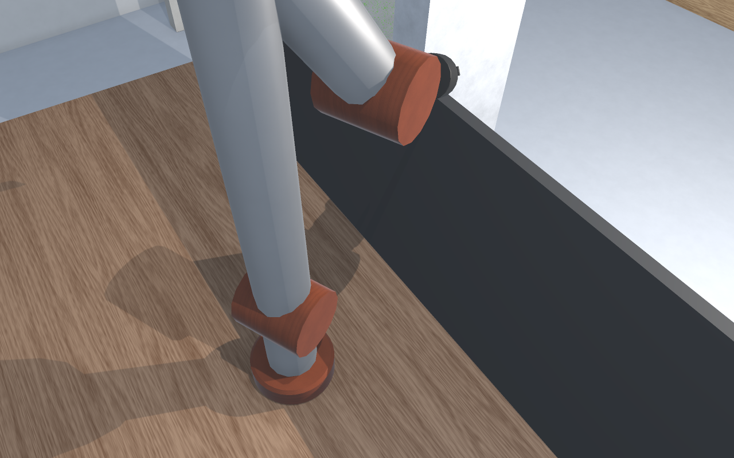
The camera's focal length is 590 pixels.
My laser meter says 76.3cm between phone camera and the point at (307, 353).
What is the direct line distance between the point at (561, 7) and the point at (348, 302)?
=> Roughly 327.1cm
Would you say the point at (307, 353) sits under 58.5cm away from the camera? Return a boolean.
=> False
